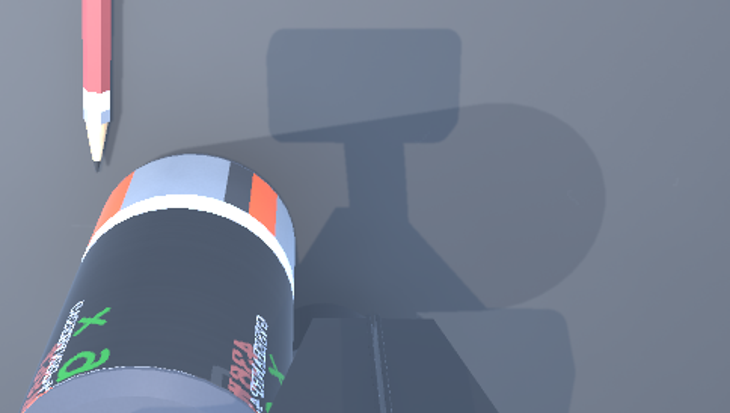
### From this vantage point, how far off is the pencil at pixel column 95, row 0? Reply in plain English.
The pencil at pixel column 95, row 0 has a depth from the camera of 270 mm.

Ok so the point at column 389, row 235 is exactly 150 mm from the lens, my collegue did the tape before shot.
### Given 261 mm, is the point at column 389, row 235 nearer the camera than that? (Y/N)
Y

